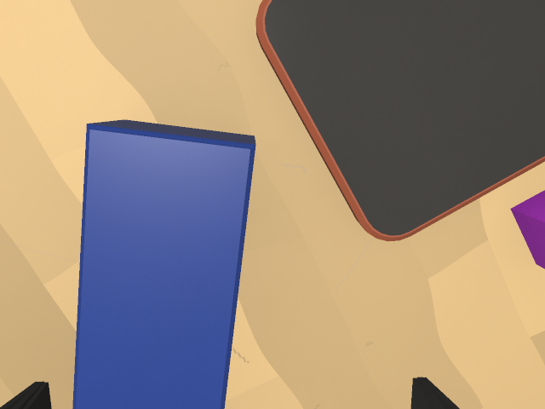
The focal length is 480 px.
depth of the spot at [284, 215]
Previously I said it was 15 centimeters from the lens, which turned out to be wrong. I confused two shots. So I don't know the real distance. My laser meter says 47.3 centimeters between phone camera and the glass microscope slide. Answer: The camera is 13.1 centimeters from the spot at [284, 215].
